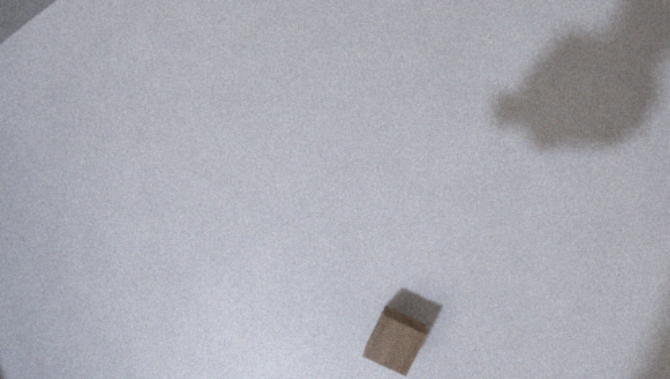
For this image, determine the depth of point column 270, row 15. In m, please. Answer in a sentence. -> The camera is 0.396m from point column 270, row 15.
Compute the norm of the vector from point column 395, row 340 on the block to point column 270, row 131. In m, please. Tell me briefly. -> Straight line: 0.19m.
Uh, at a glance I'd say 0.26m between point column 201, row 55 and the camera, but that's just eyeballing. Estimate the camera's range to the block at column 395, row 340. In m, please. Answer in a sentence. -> The camera is 0.334m from the block at column 395, row 340.
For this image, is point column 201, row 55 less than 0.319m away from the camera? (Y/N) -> N
